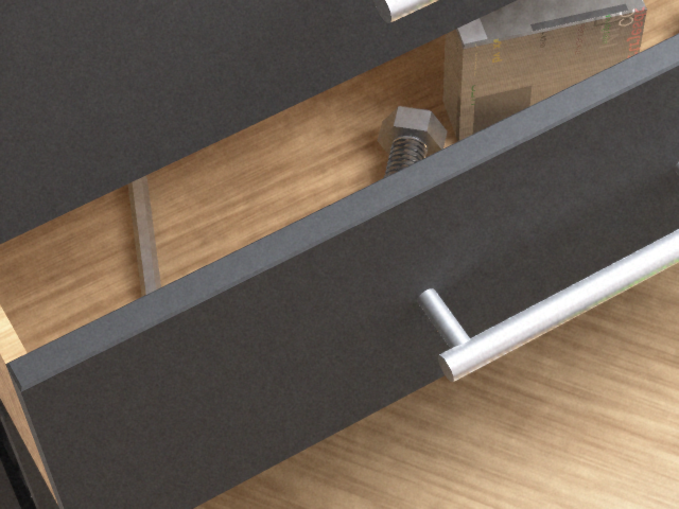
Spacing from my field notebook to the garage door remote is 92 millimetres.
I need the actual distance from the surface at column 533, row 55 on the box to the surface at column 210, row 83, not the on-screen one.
Estimated: 215 millimetres.
